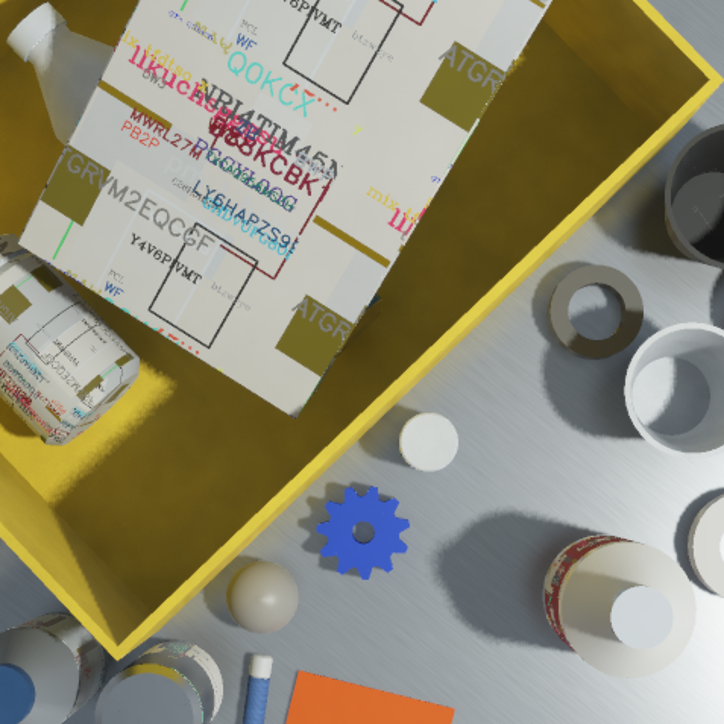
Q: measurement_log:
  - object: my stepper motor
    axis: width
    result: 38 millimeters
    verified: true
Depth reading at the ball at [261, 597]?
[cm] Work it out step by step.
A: True size ~ 3.9 cm
Opposite edges: (226, 598), (298, 598)
Apparent size = 298 - 226 = 72 px
Focal length ~ 1930 px
Distance from the camera = focal length * true size / apparent size = 1930 * 3.9 / 72 = 104.5 cm
